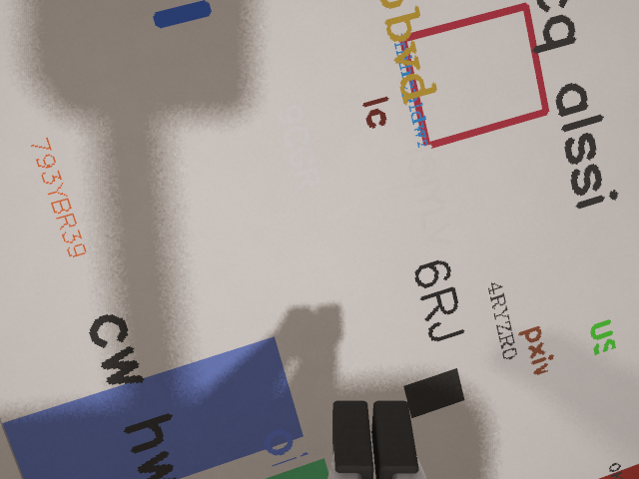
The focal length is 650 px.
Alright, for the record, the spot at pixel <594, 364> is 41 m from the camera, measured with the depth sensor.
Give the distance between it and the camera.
41 m can't be right. It looks like about 0.182 m.
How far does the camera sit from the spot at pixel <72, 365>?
The camera is 0.153 m from the spot at pixel <72, 365>.
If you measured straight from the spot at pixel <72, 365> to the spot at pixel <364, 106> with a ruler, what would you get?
Estimated: 0.093 m.
